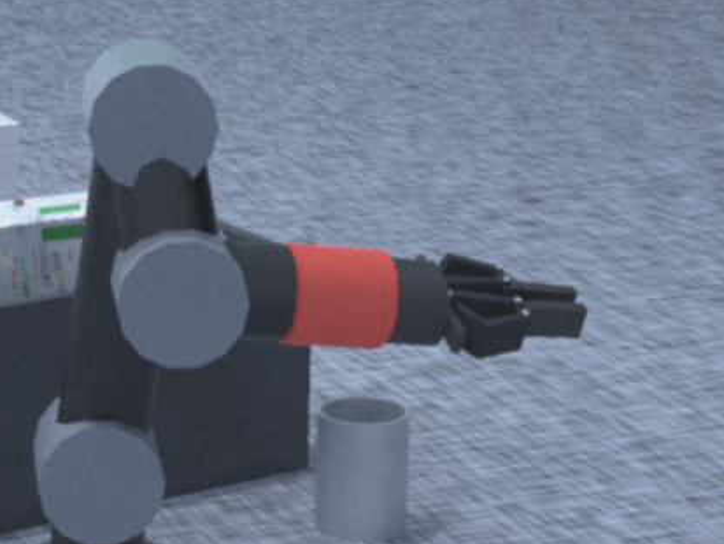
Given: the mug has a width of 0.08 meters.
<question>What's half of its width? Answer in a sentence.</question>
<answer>That comes to 0.04 meters.</answer>
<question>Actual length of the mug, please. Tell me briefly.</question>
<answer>0.13 meters end to end.</answer>
